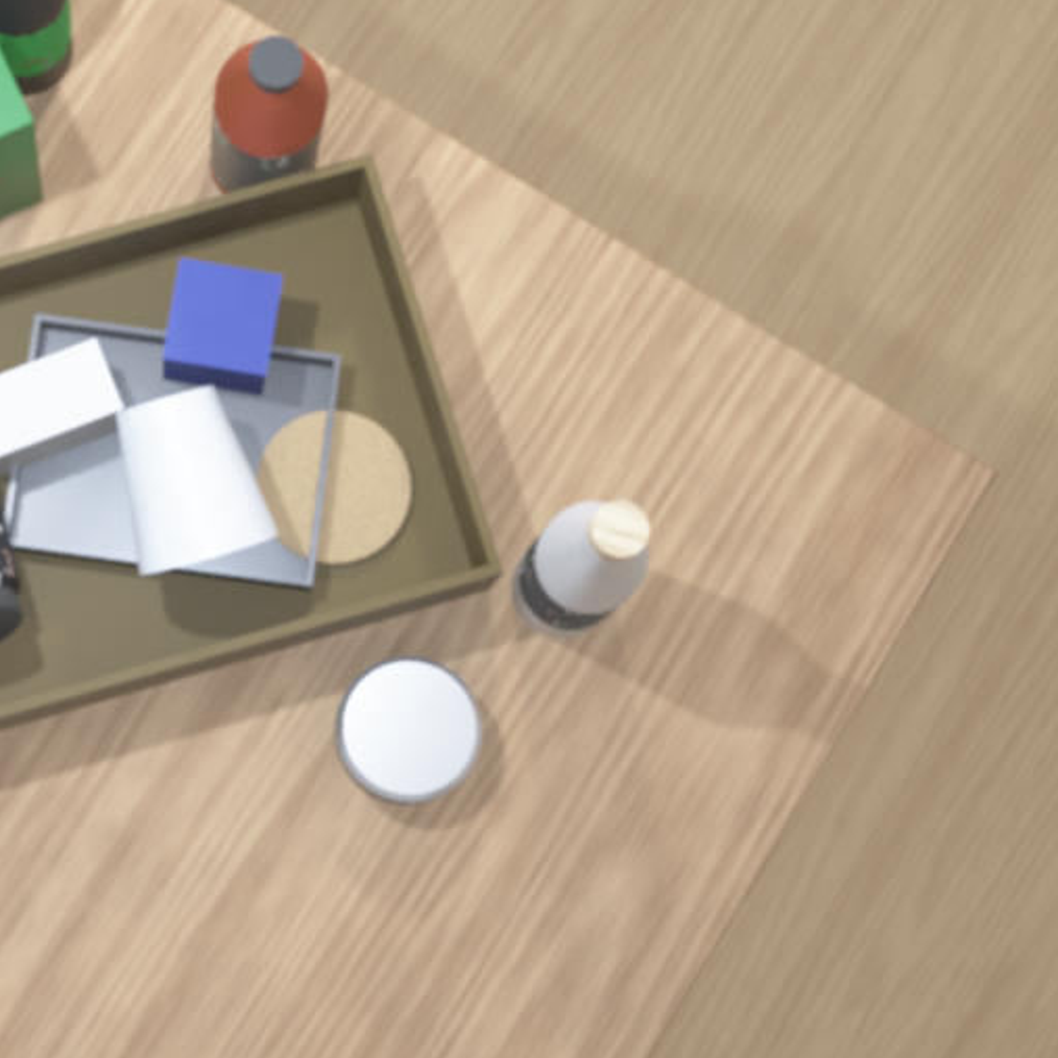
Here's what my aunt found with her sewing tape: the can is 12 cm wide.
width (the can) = 12 cm
